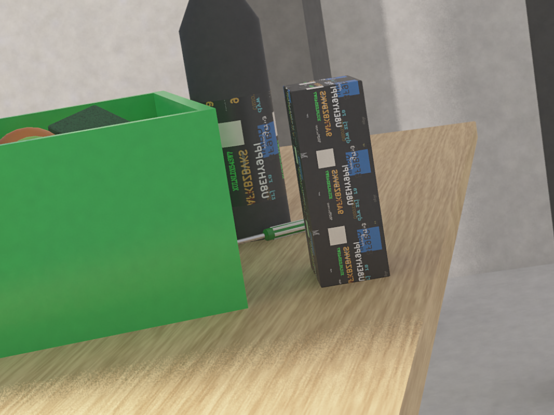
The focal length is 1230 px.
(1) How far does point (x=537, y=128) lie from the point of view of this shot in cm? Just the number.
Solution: 458.8
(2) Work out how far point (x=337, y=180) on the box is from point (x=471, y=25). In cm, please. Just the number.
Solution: 360.4
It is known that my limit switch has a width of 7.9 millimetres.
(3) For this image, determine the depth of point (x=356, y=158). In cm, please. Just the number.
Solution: 105
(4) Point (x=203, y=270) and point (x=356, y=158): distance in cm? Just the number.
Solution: 16.1
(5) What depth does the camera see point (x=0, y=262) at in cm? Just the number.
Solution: 98.8
